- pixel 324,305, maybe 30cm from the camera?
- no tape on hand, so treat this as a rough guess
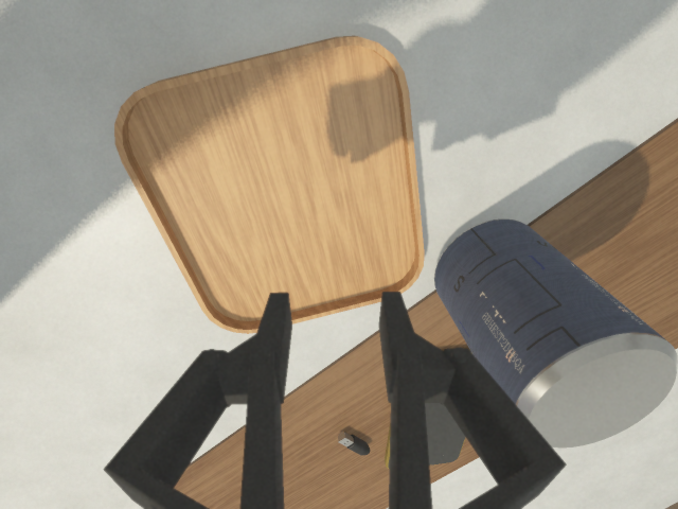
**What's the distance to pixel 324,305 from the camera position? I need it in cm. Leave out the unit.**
25.4

